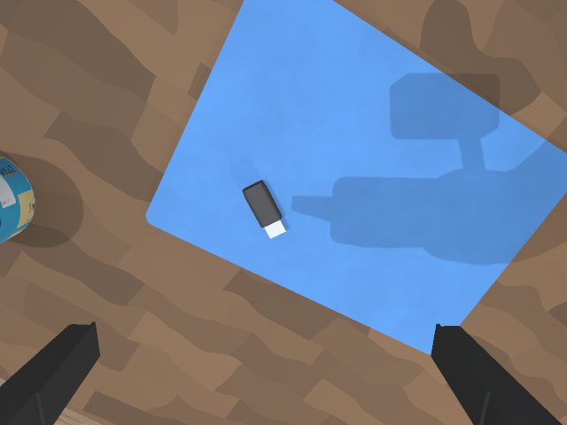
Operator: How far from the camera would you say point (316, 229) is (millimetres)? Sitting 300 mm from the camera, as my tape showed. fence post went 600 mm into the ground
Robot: 300
